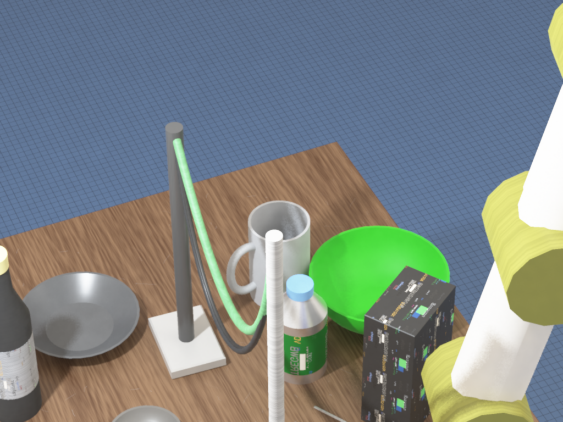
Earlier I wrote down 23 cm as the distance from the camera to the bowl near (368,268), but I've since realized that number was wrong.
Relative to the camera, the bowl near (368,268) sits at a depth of 226 cm.
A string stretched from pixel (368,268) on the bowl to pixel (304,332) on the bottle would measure 21 cm.
